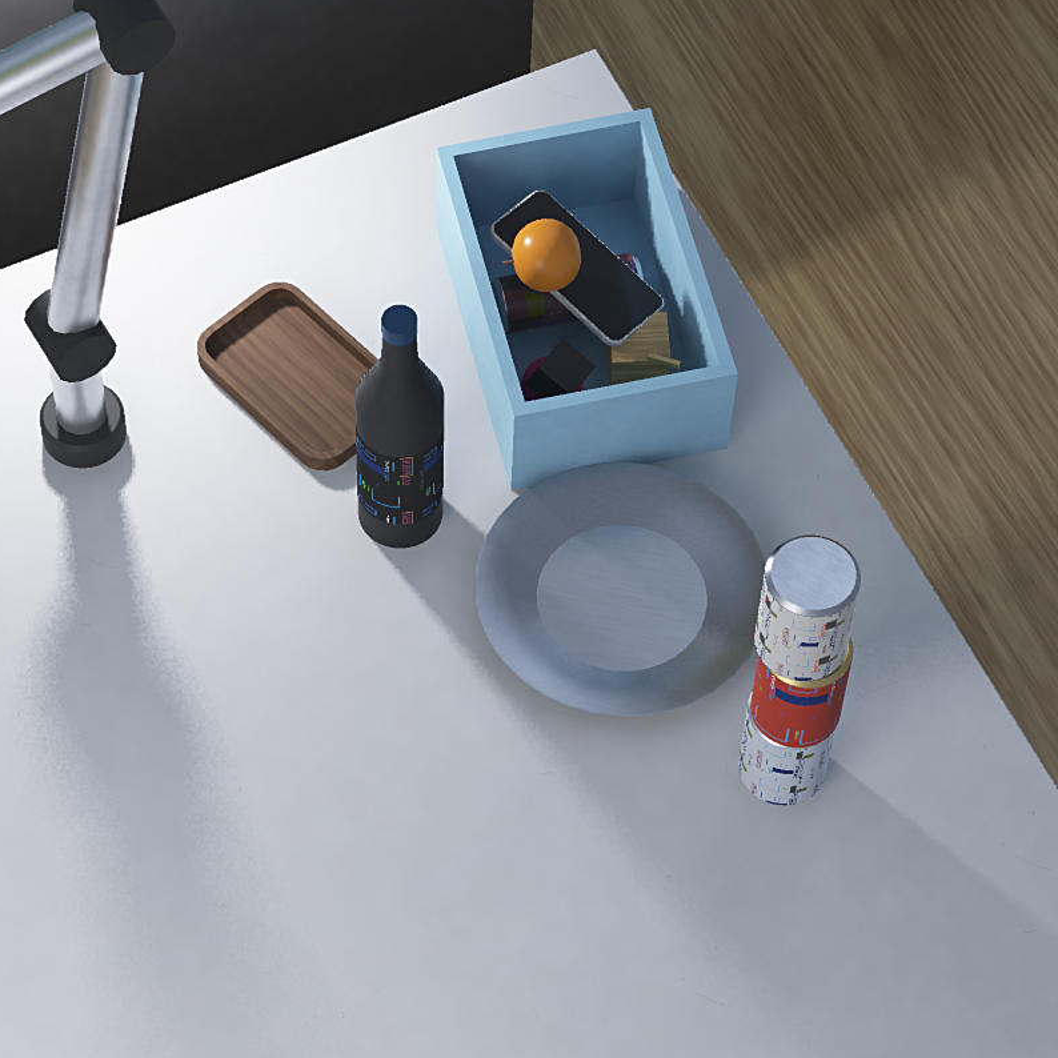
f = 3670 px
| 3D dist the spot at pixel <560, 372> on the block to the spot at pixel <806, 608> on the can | 0.48 m. |
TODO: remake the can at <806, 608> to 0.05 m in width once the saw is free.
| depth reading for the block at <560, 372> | 3.23 m. |
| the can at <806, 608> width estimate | 0.07 m. |
